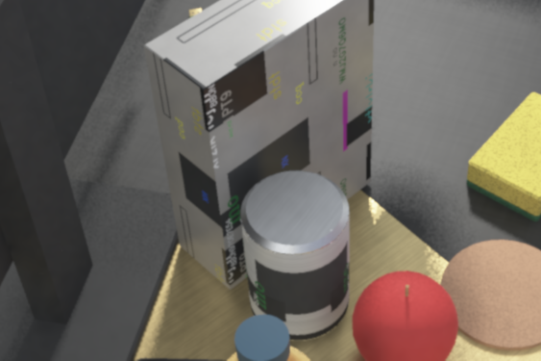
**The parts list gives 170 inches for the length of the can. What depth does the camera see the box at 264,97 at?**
approximately 29 inches

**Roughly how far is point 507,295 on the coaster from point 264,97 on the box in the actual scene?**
approximately 10 inches

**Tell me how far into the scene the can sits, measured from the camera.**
approximately 28 inches

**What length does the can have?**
170 inches can't be right. It looks like about 5 inches.

